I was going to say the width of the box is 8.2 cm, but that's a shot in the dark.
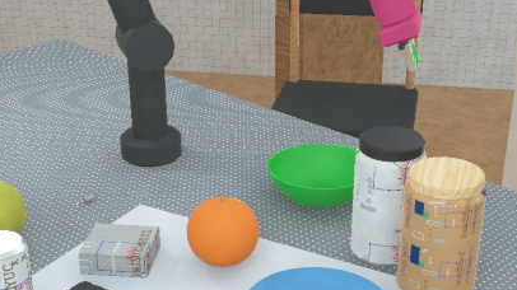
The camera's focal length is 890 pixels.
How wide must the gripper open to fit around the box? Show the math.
Depth ≈ 102.4 cm
Opposite edges: (82, 248), (157, 252)
Apparent size = √((157 − 82)² + (252 − 248)²) = 75 px
True size = depth × apparent size ÷ focal length = 102.4 × 75 ÷ 890 = 8.6 cm
